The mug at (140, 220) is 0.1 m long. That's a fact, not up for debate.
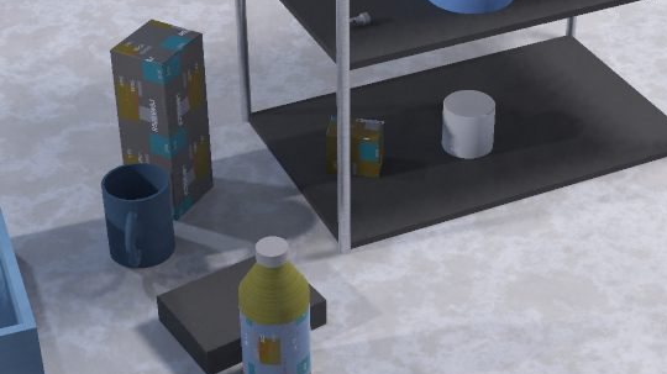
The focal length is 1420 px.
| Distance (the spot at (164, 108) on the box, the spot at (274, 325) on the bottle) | 0.3 m. |
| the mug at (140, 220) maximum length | 0.1 m. |
